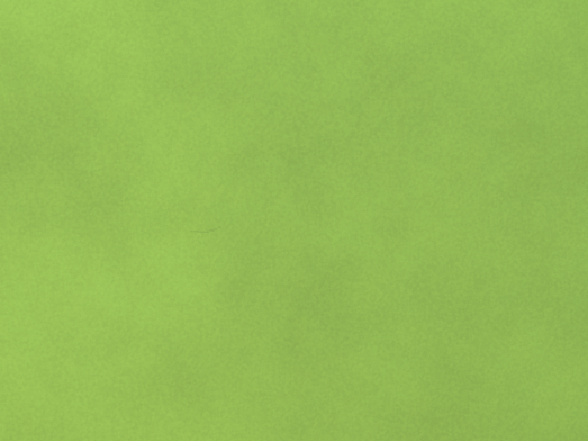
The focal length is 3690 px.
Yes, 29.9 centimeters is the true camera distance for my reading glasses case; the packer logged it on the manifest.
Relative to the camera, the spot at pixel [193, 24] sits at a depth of 75.2 centimeters.
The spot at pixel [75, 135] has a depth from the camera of 75.2 centimeters.
